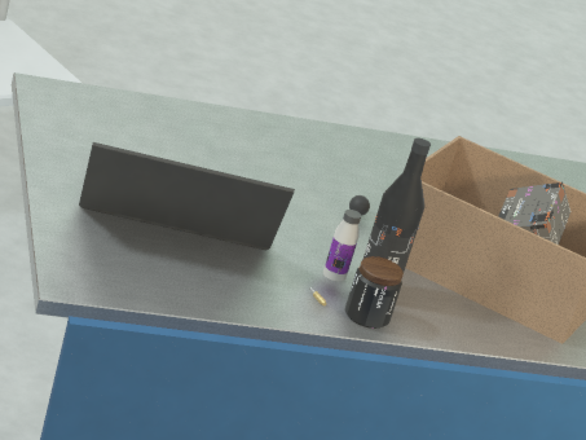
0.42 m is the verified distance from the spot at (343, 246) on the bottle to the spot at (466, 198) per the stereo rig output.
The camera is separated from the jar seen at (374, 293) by 3.29 m.
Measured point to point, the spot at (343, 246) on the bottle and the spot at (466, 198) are 0.42 m apart.
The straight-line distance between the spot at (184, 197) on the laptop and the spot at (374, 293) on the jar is 0.37 m.
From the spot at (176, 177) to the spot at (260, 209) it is 0.16 m.
